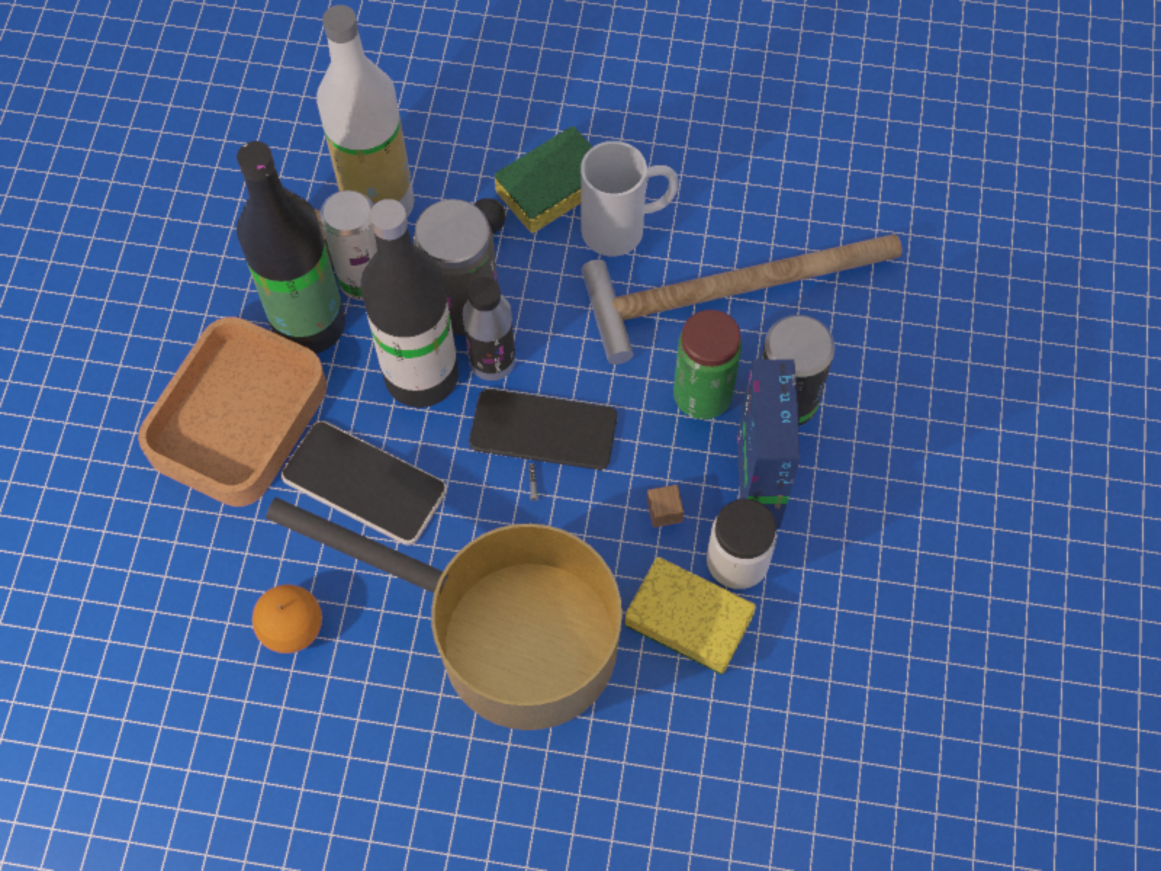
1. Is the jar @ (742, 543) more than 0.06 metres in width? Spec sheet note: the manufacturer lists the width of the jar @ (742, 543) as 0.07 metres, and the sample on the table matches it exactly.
Yes
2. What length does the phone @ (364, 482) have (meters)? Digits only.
0.19
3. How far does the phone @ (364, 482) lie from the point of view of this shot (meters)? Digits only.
1.97
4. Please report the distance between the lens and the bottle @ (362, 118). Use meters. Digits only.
1.91
